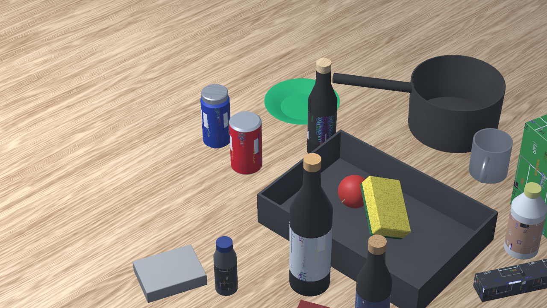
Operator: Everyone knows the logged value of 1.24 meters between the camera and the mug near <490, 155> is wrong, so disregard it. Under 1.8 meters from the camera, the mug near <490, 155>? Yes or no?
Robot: No
